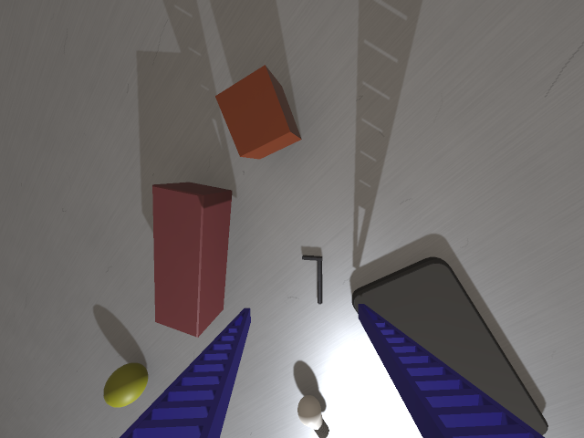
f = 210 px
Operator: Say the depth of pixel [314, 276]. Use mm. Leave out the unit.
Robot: 177
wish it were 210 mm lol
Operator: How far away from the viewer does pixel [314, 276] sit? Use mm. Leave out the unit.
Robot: 177
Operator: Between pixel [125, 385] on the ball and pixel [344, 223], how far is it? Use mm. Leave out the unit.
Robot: 284
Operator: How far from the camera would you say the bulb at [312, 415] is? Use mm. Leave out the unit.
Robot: 185
